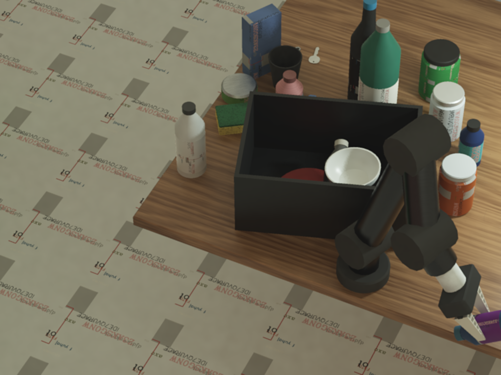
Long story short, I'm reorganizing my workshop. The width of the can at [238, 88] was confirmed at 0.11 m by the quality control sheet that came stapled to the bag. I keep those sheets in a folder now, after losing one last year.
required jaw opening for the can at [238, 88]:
0.11 m.
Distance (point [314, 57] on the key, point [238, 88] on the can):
0.31 m.
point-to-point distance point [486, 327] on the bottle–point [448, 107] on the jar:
0.85 m.
